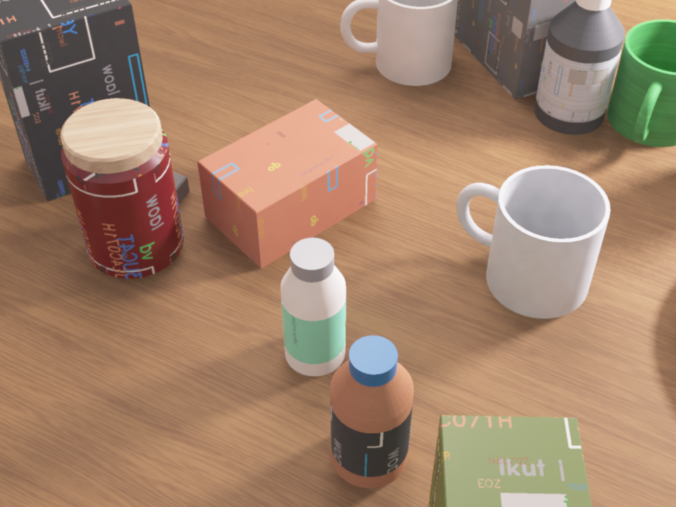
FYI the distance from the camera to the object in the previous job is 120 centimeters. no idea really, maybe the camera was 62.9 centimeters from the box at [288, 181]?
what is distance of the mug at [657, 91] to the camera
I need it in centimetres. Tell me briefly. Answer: Estimated at 85.3 cm.
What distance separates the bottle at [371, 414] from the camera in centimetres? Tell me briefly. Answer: About 60.9 cm from the camera.
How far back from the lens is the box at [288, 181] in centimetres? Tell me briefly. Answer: The camera is 78.4 cm from the box at [288, 181].
